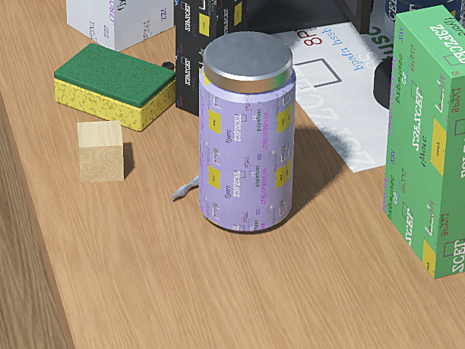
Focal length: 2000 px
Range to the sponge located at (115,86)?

165 cm.

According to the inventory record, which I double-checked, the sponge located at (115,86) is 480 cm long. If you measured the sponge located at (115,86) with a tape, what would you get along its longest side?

I think there's been a mix-up: it looks like 10 cm, not 480 cm.

